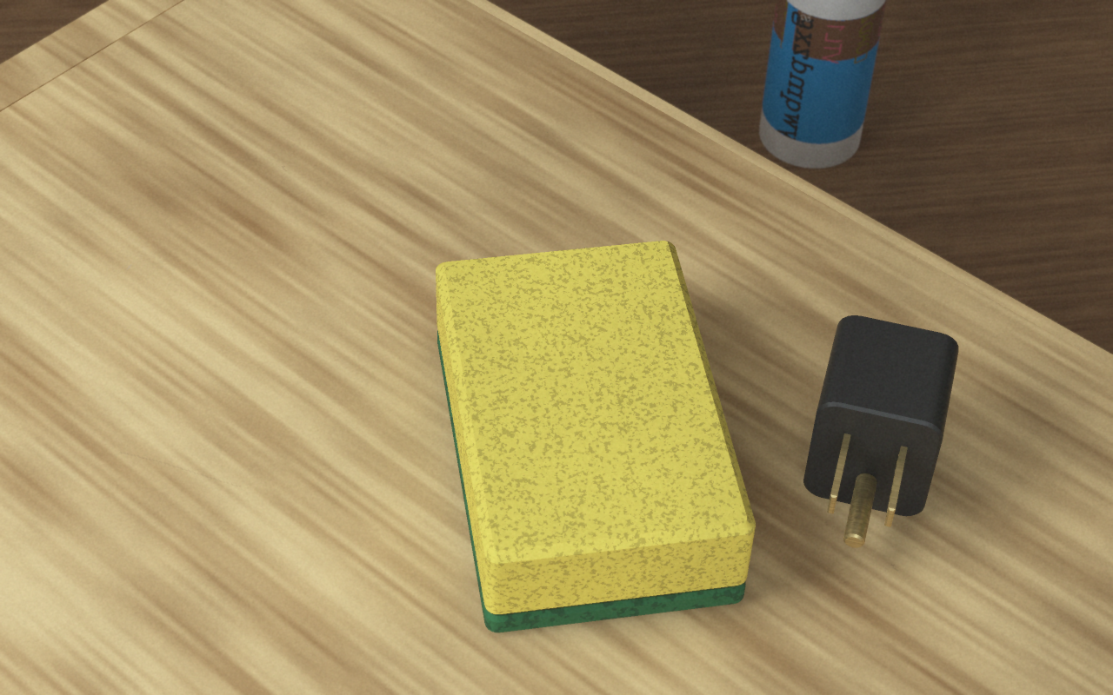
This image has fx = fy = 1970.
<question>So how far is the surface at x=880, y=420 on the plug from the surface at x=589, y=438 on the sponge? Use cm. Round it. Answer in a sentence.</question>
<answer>It comes to 6 cm.</answer>
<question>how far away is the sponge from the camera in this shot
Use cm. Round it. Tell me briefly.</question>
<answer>Roughly 43 cm.</answer>
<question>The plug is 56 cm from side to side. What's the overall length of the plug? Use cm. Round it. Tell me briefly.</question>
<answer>around 5 cm</answer>
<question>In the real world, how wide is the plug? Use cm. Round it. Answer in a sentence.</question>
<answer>56 cm can't be right. It looks like about 3 cm.</answer>
